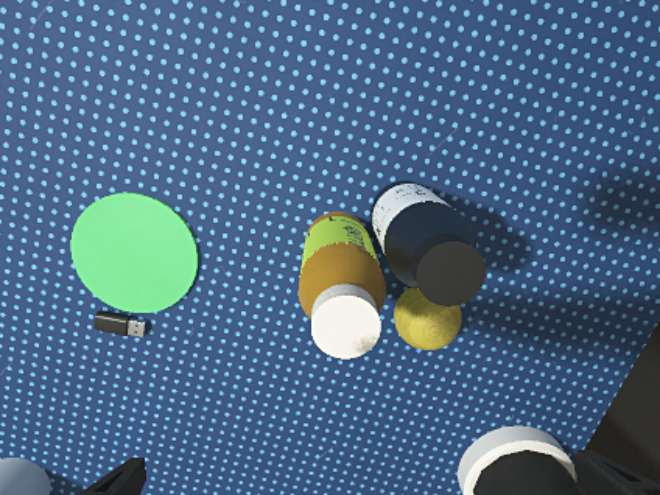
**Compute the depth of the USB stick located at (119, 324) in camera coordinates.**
322 millimetres

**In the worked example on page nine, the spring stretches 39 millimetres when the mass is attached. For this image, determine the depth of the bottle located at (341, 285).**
198 millimetres

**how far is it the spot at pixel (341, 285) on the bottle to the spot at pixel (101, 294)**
211 millimetres

